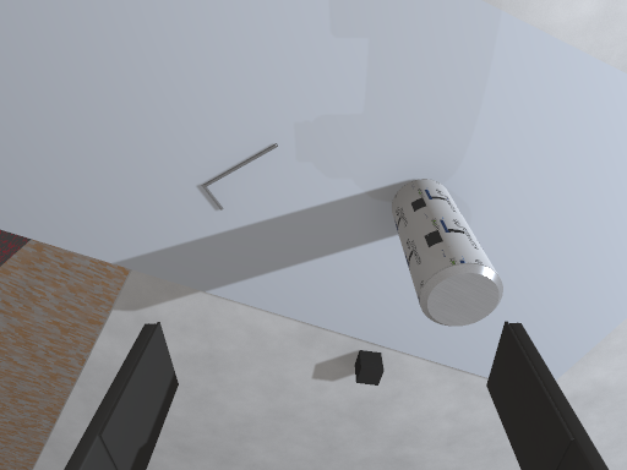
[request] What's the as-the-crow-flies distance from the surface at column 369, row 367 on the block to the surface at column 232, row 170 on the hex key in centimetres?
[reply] 27.1 centimetres.
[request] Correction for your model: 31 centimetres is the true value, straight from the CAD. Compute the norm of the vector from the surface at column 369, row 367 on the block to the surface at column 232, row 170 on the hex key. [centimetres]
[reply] 31 centimetres.
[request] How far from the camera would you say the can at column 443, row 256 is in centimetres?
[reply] 29.4 centimetres.
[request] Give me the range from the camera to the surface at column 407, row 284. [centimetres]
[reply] 48.2 centimetres.
